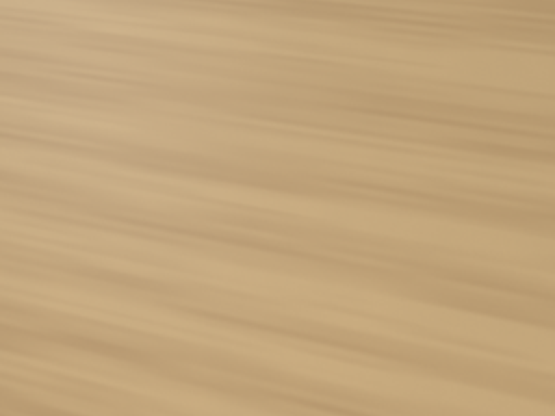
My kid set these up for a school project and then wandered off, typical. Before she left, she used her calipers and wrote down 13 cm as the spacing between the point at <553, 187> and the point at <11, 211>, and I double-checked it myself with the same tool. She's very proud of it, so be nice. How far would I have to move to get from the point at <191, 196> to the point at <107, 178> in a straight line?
2.3 cm
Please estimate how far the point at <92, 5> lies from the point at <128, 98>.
3.6 cm
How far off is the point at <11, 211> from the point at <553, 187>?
13 cm
